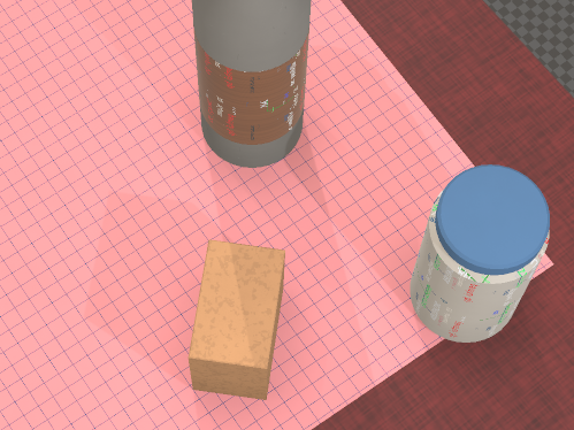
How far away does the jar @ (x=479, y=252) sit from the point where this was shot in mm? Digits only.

894

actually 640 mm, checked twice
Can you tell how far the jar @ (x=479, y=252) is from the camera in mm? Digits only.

640

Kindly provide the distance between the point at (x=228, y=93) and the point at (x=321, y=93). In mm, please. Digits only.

103

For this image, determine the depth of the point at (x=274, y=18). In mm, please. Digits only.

640

